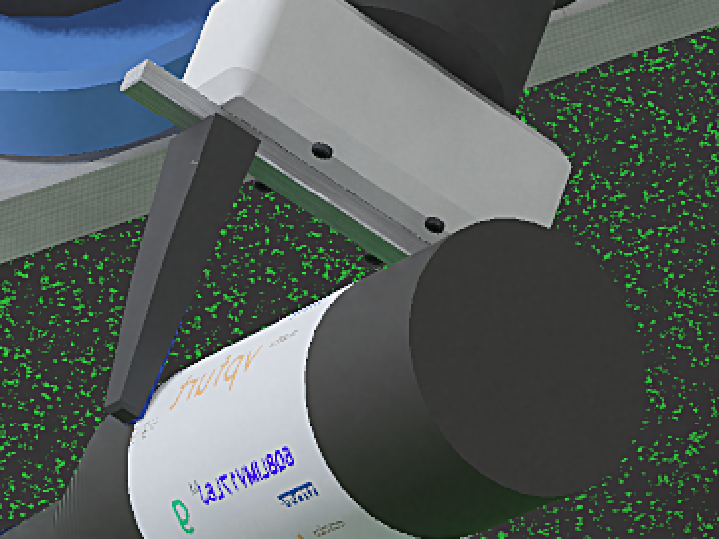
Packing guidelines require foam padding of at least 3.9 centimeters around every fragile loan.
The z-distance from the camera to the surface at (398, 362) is 87.5 centimeters.
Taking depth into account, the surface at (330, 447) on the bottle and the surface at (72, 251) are 173.6 centimeters apart.
